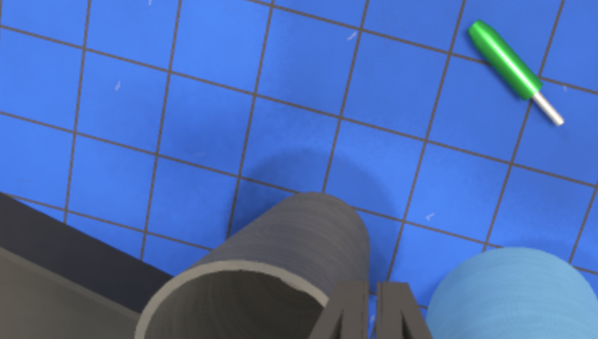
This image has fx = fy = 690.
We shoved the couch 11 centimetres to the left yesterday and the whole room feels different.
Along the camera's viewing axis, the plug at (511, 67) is 27 centimetres out.
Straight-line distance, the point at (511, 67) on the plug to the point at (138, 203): 18 centimetres.
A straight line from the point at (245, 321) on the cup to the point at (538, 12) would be 18 centimetres long.
